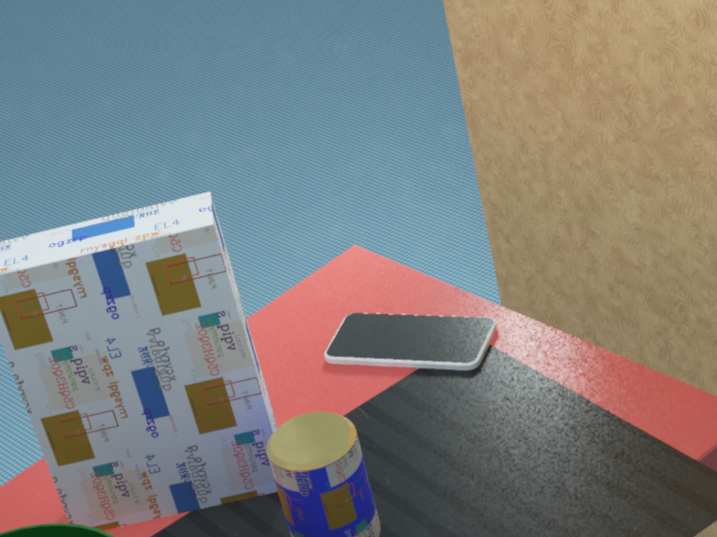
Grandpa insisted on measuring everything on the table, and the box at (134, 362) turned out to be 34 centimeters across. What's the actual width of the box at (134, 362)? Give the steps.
Real span ≈ 34.0 cm (from the question)
No estimate is needed, so the answer is 34.0 cm.
